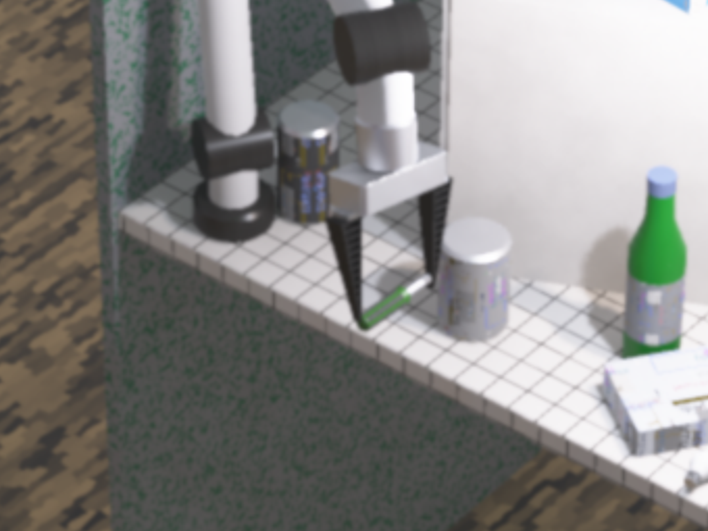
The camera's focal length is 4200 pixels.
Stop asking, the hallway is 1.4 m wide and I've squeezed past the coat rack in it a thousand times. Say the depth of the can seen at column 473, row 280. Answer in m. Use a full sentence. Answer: In camera coordinates, the can seen at column 473, row 280 has a depth of 4.2 m.
